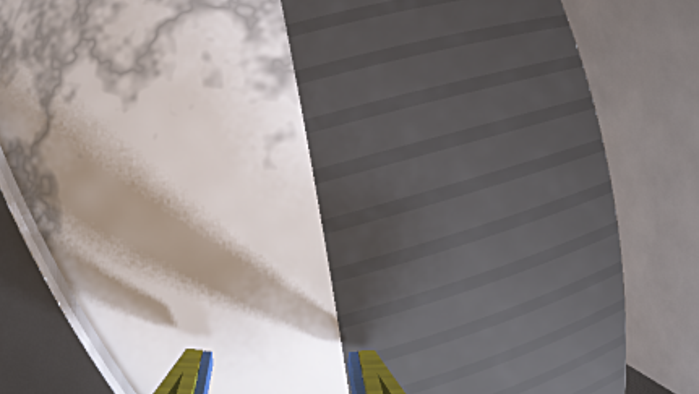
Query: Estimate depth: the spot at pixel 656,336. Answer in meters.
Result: Depth: 0.48 meters.
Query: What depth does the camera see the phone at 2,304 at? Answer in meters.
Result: Looks like 0.099 meters.
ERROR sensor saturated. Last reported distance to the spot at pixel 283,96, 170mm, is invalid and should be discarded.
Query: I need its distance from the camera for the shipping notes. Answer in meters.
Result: I'd say 0.113 meters.
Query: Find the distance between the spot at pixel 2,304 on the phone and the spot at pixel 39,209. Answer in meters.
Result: That's roughly 0.032 meters.
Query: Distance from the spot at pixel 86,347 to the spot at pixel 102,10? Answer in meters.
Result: Close to 0.1 meters.
